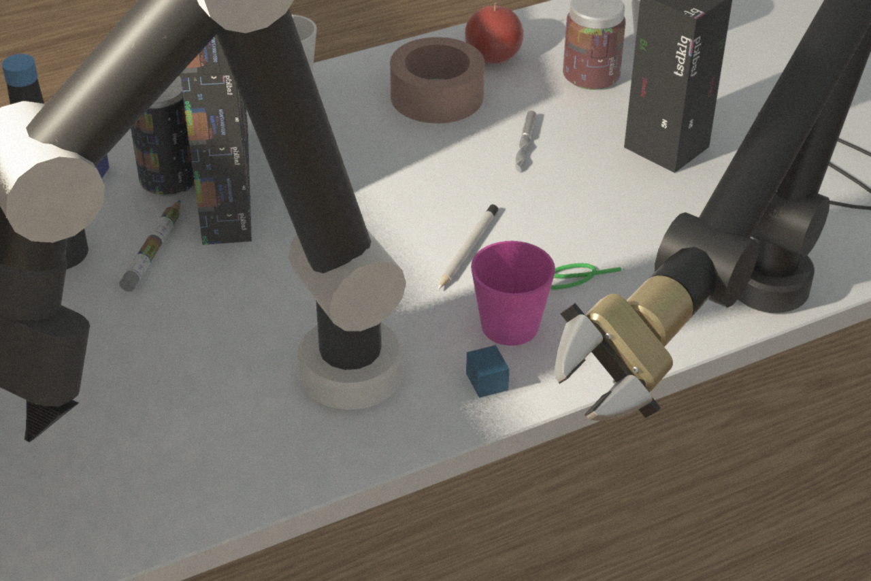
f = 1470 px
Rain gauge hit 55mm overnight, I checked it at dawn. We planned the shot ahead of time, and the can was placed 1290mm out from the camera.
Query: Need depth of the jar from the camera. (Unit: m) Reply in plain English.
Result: It's 1.42 m away.
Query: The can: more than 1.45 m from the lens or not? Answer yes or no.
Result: no
